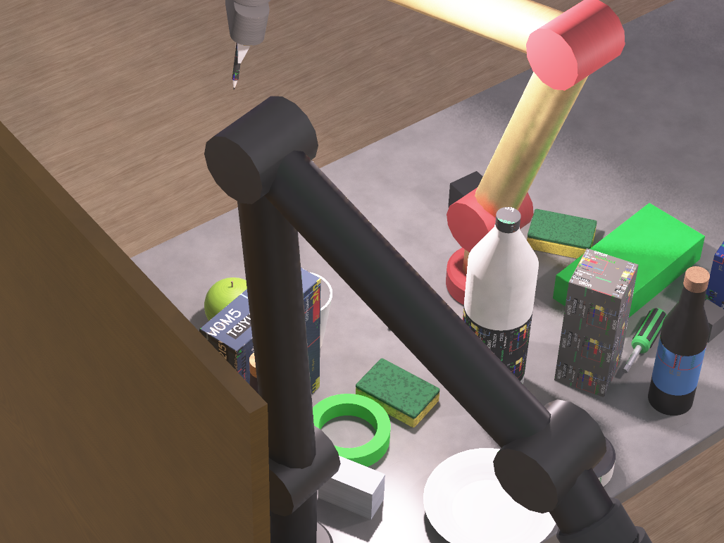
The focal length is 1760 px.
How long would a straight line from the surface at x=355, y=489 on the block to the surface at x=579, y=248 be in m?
0.57
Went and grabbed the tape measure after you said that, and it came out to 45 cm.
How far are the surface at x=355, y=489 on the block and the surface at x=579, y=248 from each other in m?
0.45
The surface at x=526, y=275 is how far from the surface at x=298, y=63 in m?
1.83
